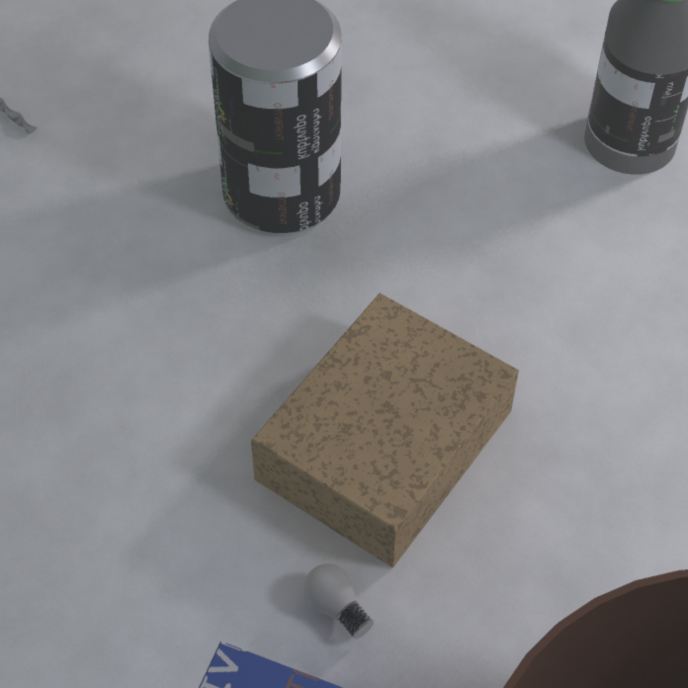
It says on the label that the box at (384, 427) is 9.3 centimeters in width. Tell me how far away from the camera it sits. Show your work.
Real size = 9.3 cm (as stated)
Edge pixels: (313, 369), (459, 479)
Size in pixels = √((459 − 313)² + (479 − 369)²) = 183 px
Focal length ≈ 1410 px
Depth = focal length × real size / size in pixels = 1410 × 9.3 / 183 = 71.7 cm
